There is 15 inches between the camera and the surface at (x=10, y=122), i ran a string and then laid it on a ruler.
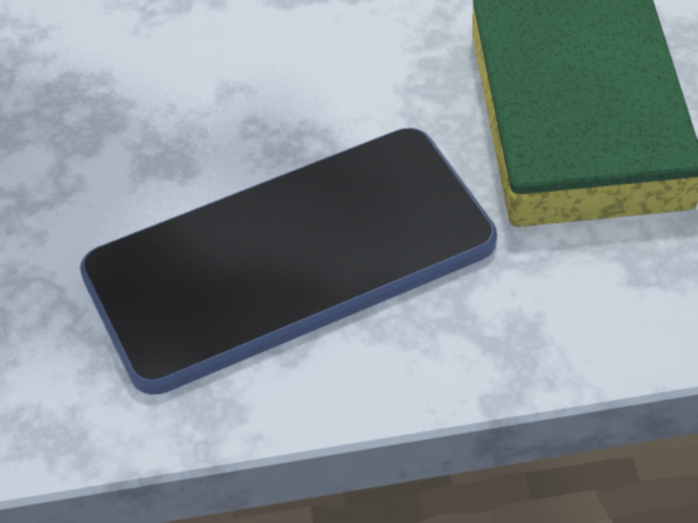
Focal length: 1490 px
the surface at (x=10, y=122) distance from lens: 15 inches
